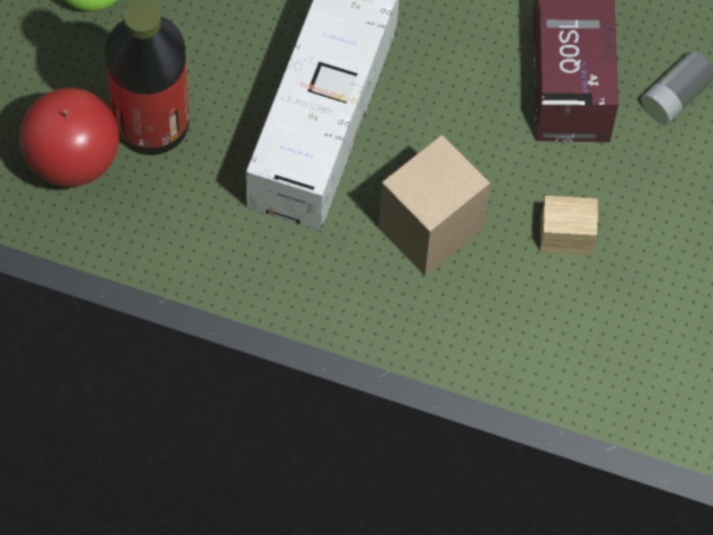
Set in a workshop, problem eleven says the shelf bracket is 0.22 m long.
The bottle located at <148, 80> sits 2.45 m from the camera.
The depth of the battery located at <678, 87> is 2.57 m.
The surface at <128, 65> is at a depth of 2.44 m.
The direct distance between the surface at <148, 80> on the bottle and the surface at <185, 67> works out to 0.05 m.
